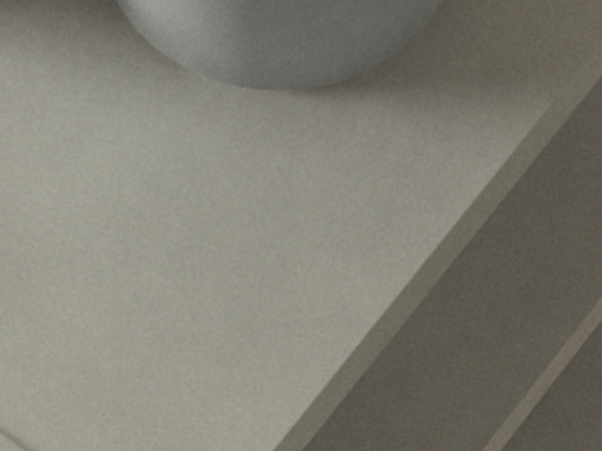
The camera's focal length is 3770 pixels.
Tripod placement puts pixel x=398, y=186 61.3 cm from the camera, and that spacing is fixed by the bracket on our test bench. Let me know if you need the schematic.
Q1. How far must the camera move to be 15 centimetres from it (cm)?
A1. It works out to 46.3 centimetres.

